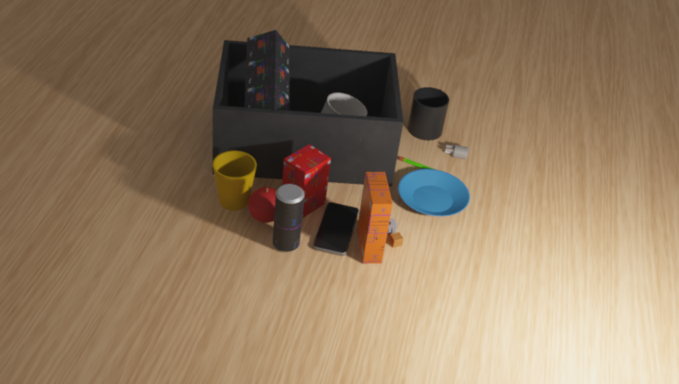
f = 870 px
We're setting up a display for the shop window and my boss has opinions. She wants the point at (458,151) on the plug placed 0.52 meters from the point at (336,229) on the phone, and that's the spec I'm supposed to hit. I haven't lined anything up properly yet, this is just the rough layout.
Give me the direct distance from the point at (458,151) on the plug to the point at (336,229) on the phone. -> roughly 0.38 meters
